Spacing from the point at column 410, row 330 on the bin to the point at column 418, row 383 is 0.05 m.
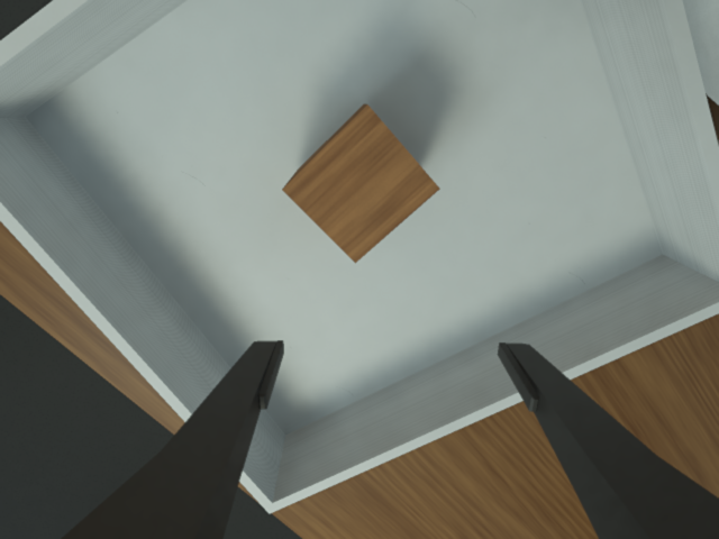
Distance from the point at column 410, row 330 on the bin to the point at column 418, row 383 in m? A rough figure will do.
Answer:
0.05
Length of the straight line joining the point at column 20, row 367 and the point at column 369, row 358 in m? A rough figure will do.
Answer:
1.64
